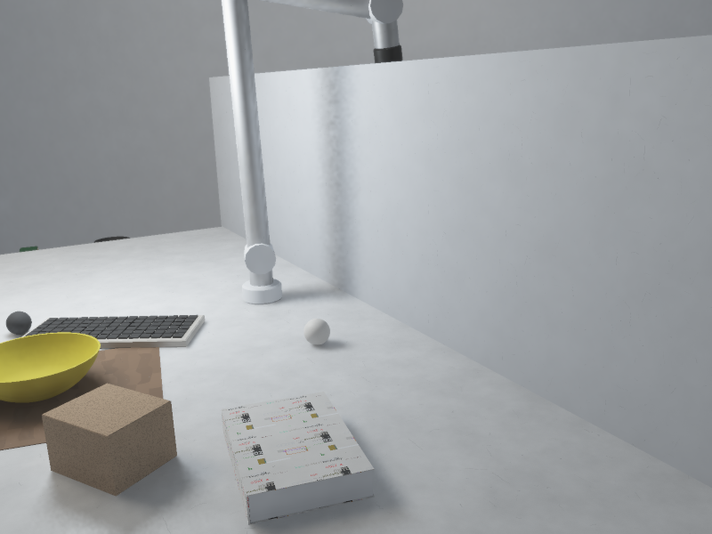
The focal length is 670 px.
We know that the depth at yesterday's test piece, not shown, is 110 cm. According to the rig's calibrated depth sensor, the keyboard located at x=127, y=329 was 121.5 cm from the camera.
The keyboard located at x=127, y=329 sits 121.5 cm from the camera.
